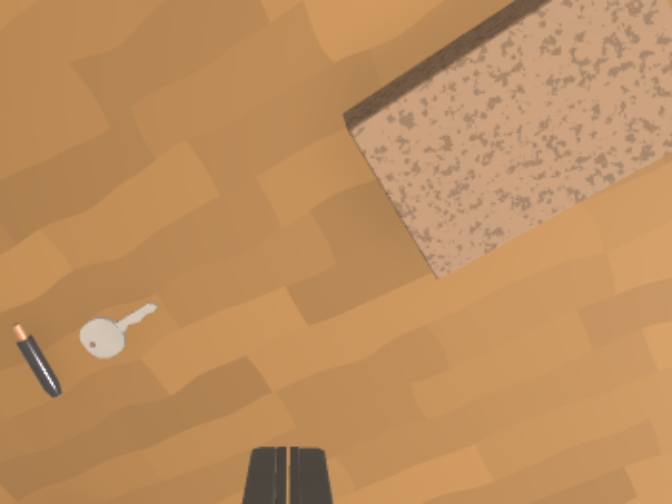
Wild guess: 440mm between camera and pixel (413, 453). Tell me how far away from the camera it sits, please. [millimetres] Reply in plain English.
About 374mm.
